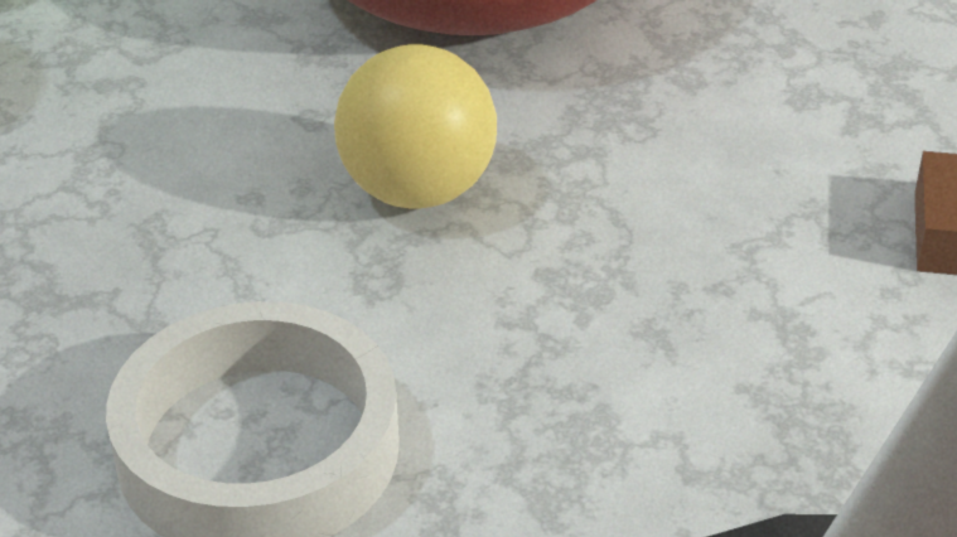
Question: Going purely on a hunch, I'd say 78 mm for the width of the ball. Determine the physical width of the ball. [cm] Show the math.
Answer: Depth ~ 67.3 cm
Edge pixels: (334, 126), (496, 126)
Apparent size = 496 - 334 = 162 px
Focal length ~ 1790 px
True size = depth * apparent size / focal length = 67.3 * 162 / 1790 = 6.1 cm
